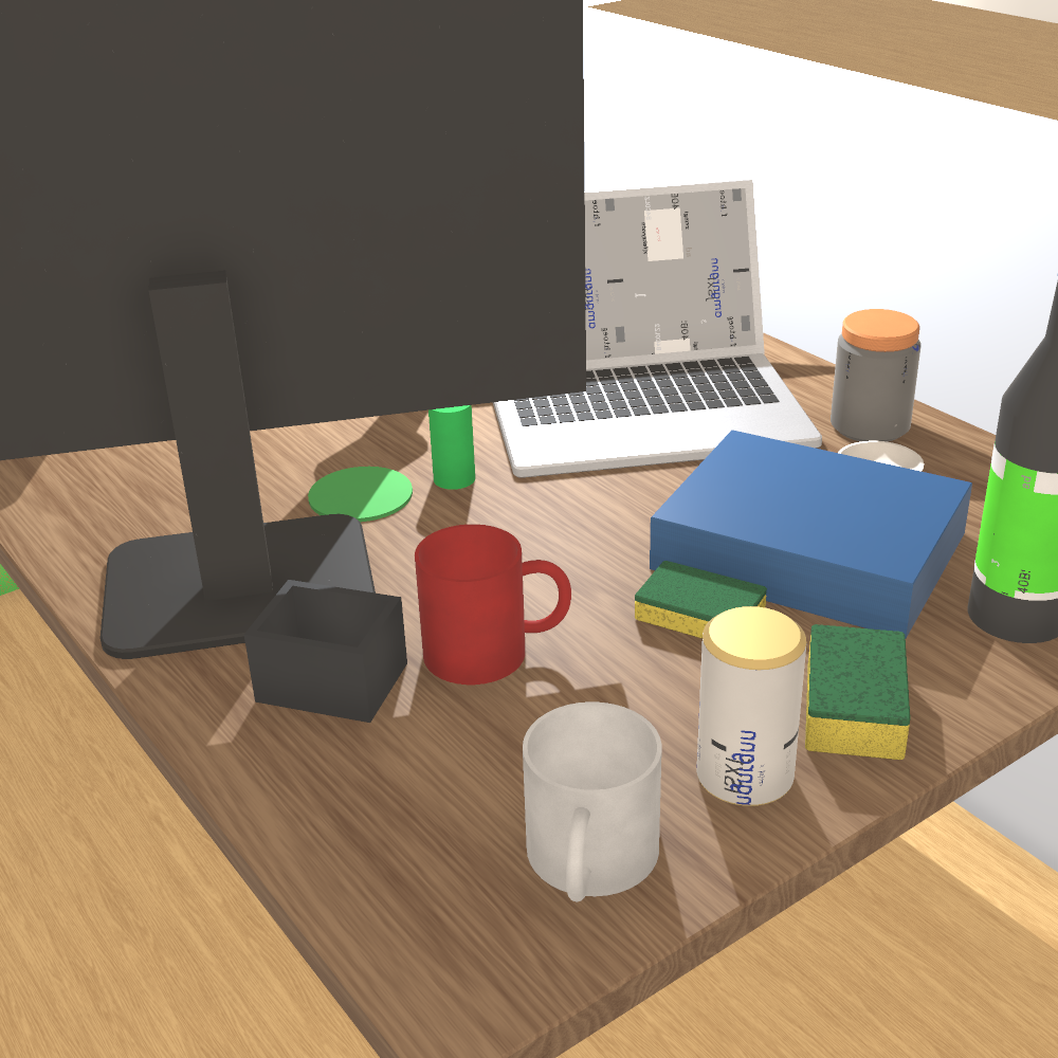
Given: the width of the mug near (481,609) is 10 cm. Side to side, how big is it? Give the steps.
Actual span ~ 10.0 cm (your figure)
No estimate is needed, so the answer is 10.0 cm.
